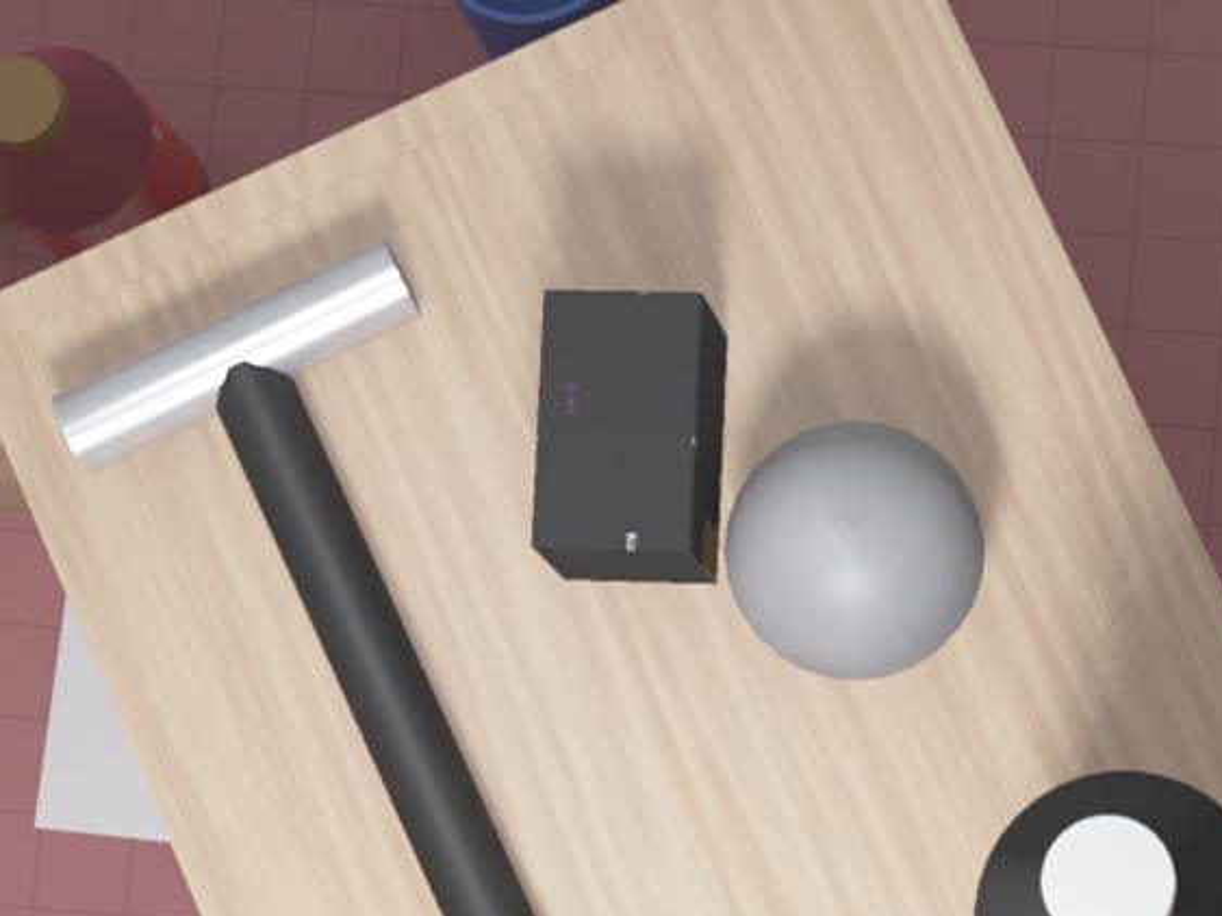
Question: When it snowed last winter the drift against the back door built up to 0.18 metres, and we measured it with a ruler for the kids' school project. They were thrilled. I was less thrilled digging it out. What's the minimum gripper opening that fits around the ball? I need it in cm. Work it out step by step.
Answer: Distance from the camera ≈ 137.3 cm
Endpoints: (764, 460), (945, 641)
Size in the image = √((945 − 764)² + (641 − 460)²) = 256 px
Focal length ≈ 4830 px
Real size = distance from the camera × size in the image ÷ focal length = 137.3 × 256 ÷ 4830 = 7.3 cm
